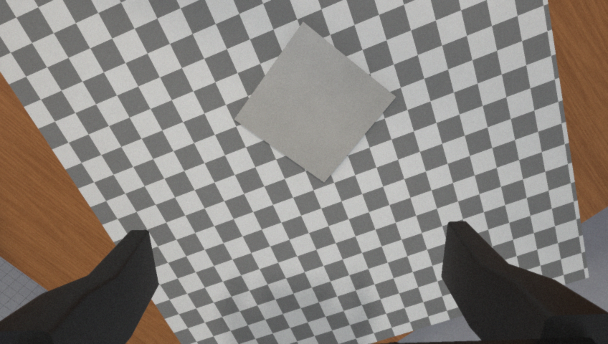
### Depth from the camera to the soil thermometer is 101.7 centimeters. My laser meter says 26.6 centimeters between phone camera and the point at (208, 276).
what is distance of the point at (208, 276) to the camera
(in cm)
26.6

